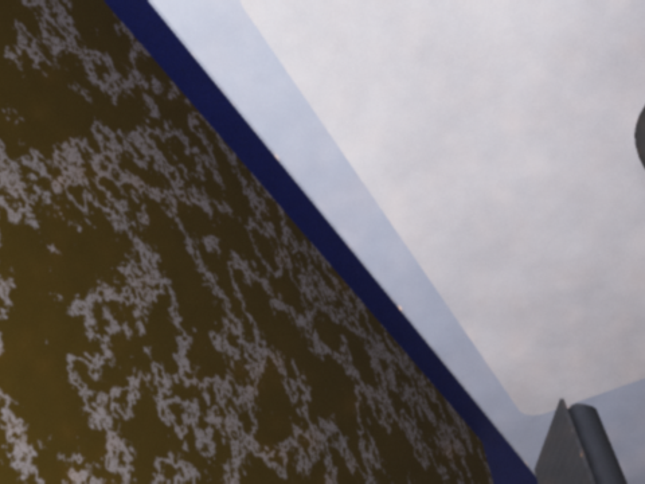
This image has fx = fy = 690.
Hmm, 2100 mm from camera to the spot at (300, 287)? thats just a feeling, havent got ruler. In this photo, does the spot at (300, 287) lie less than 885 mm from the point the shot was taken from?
No
